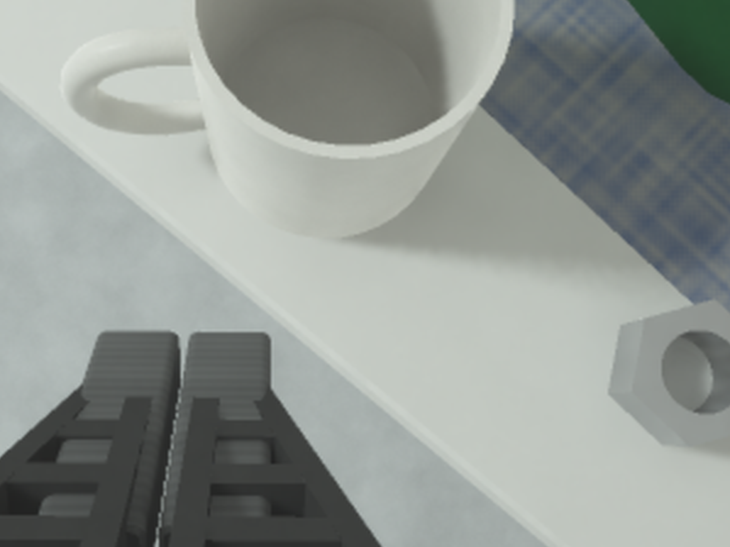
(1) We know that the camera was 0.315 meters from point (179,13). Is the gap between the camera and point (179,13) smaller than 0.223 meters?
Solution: No
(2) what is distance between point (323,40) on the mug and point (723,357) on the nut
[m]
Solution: 0.16 meters
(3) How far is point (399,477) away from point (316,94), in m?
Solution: 0.692 meters
